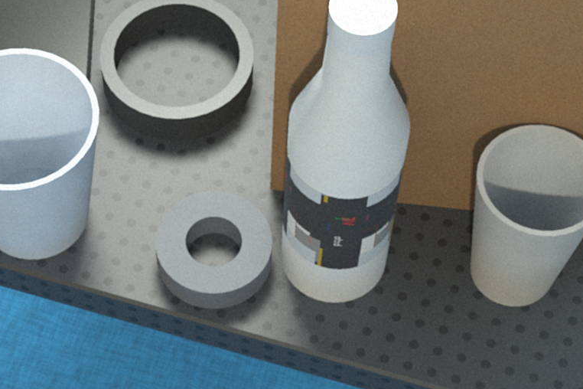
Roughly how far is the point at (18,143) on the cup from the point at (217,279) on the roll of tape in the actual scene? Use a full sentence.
The segment joining the point at (18,143) on the cup and the point at (217,279) on the roll of tape has a length of 14.3 centimeters.
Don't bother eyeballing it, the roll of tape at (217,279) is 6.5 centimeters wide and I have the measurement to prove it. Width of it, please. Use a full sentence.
The physical width of the roll of tape at (217,279) comes out to 6.5 centimeters.
